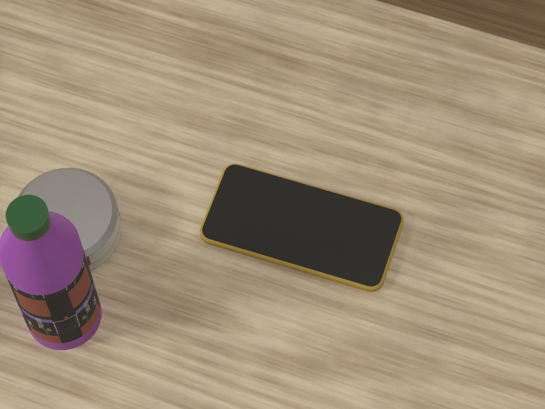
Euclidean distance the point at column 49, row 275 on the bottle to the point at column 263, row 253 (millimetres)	209
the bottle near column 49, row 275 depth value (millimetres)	1191
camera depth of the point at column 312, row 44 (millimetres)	1429
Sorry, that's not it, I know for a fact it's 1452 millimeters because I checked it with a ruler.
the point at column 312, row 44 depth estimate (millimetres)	1452
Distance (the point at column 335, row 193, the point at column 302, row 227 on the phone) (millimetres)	42
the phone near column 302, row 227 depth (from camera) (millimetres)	1363
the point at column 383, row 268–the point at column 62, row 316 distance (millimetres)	265
